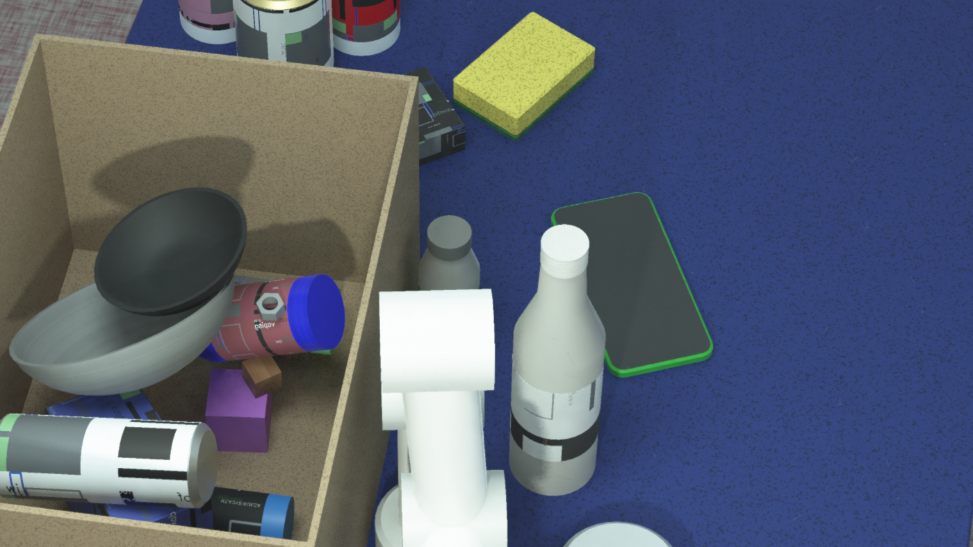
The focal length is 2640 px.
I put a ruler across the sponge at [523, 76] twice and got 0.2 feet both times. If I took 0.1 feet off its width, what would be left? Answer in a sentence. That comes to 0.1 feet.
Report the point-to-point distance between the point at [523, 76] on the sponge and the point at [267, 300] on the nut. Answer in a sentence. Between the point at [523, 76] on the sponge and the point at [267, 300] on the nut, the distance is 1 foot.
